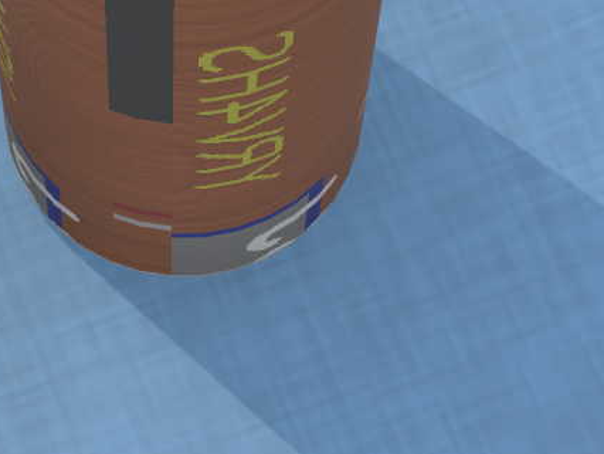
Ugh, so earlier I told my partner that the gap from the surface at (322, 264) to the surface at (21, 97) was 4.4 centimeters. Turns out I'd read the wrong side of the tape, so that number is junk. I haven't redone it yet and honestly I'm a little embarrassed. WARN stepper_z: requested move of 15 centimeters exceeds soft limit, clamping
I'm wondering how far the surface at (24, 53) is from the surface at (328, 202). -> Approximately 7.2 centimeters
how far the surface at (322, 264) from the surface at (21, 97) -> Approximately 6.3 centimeters
